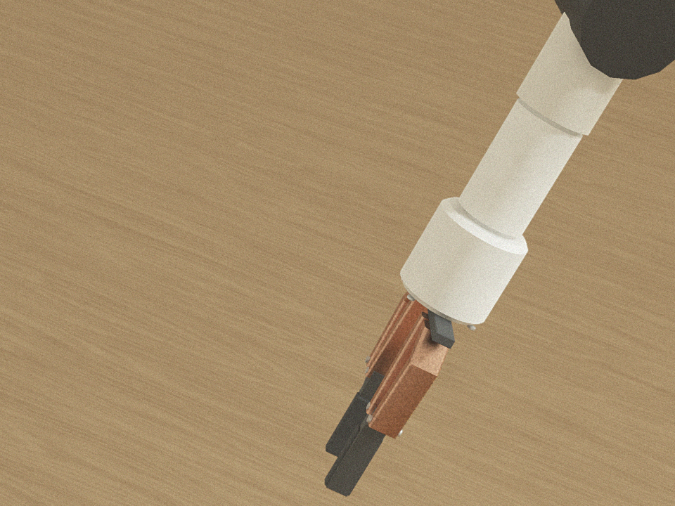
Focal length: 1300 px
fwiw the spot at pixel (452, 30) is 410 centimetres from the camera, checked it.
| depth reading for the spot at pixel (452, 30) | 410 centimetres |
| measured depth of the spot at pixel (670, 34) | 60.9 centimetres |
